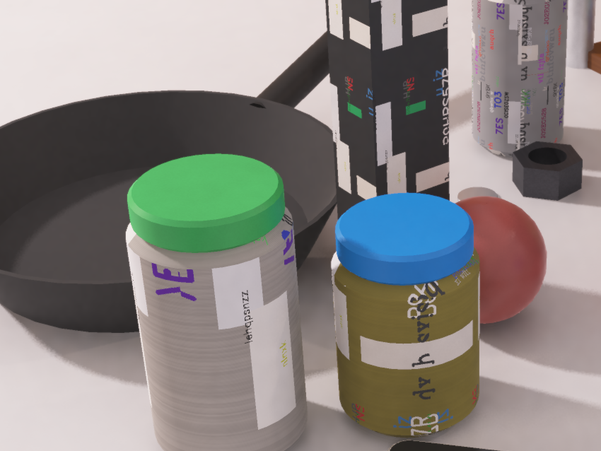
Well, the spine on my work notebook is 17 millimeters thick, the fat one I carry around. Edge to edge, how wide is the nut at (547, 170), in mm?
42 millimeters
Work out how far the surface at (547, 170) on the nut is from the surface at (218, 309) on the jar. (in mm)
315 millimeters
